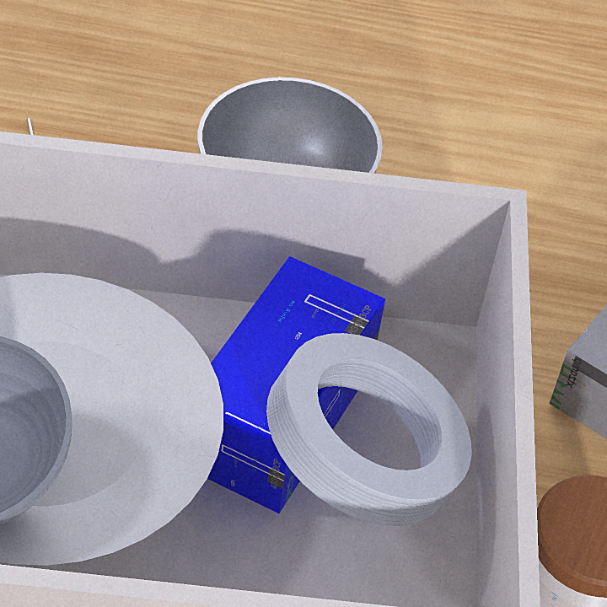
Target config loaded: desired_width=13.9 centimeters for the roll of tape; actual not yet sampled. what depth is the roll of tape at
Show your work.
Real span: about 11.0 cm
Edge pixels: (288, 363), (448, 496)
Span in pixels = sqrt((448 - 288)^2 + (496 - 363)^2) = 208 px
Focal length: about 1590 px
Distance from the camera = focal length * real span / span in pixels = 1590 * 11.0 / 208 = 84.1 cm
